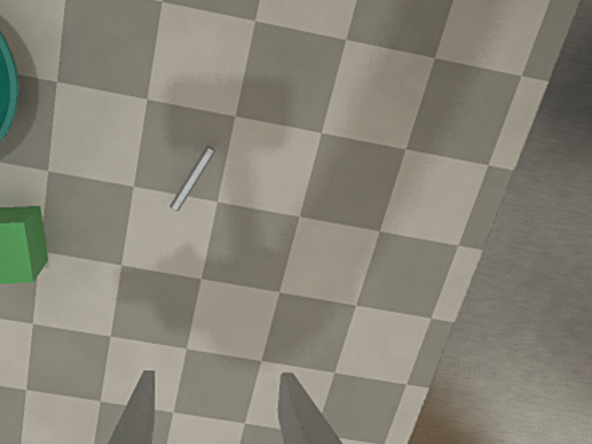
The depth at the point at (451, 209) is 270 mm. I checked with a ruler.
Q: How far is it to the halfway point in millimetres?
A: That comes to 135 mm.
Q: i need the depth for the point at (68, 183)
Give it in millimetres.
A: 232 mm.
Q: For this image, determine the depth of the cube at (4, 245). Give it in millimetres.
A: The camera is 208 mm from the cube at (4, 245).
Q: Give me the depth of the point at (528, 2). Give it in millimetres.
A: That's 250 mm.
